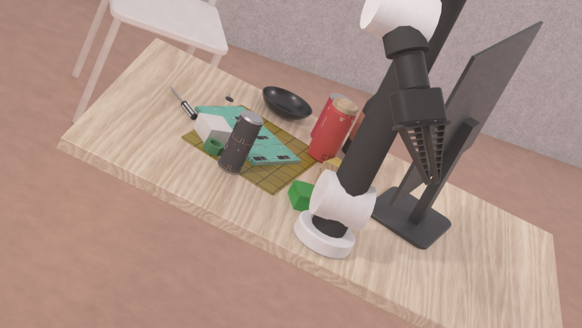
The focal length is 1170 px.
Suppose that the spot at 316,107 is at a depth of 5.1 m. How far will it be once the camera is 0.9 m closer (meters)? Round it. 4.2 m.
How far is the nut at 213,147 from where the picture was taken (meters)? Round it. 2.4 m.
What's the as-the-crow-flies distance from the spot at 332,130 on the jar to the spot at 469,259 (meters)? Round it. 0.4 m.
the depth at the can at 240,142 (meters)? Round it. 2.4 m.
